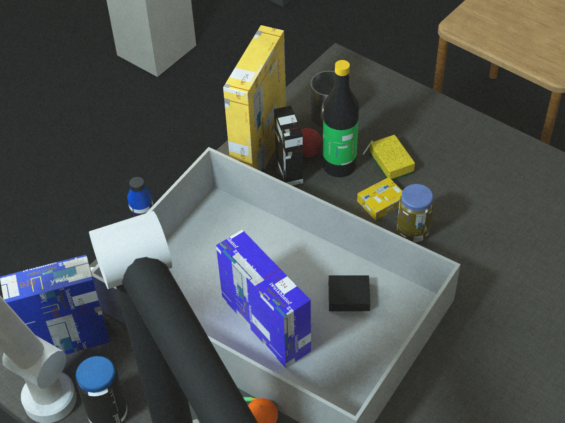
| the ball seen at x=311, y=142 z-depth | 2.27m |
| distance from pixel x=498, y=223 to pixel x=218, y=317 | 0.64m |
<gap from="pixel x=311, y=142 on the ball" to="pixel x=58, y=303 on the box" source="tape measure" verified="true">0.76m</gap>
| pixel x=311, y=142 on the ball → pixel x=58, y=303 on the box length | 0.76m |
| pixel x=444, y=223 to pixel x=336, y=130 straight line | 0.33m |
